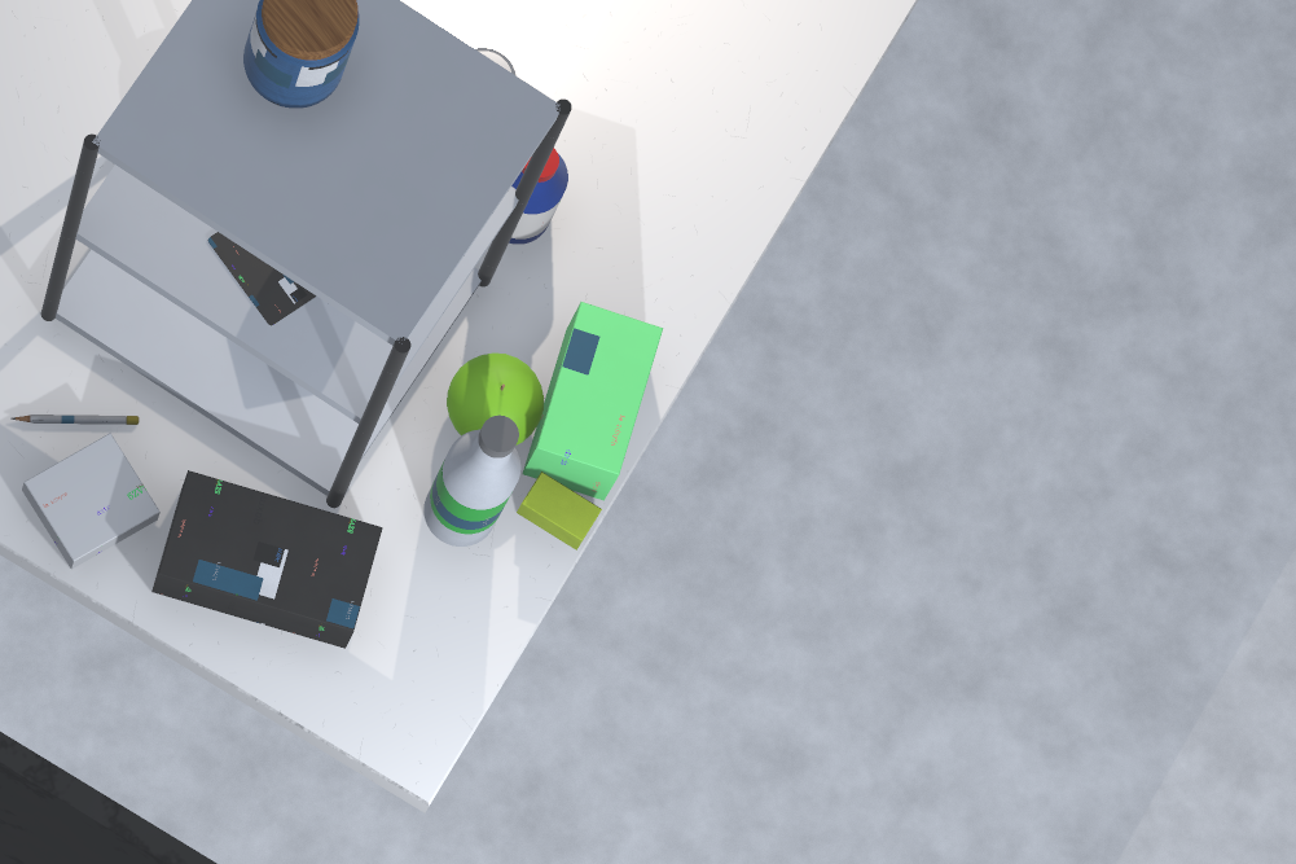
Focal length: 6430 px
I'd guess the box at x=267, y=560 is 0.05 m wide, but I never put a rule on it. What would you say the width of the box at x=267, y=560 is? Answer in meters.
0.1 meters

